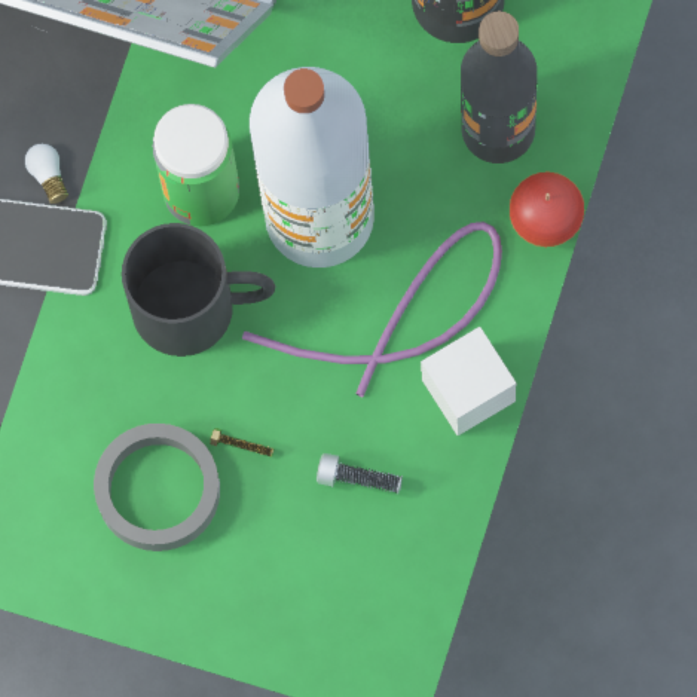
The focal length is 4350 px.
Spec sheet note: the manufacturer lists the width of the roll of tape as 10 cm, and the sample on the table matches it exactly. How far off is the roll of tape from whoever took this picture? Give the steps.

Actual span = 10.0 cm (given)
Edge pixels: (94, 487), (219, 487)
Span in pixels = 219 − 94 = 125 px
Distance from the camera = focal length × actual span / span in pixels = 4350 × 10.0 / 125 = 348.0 cm
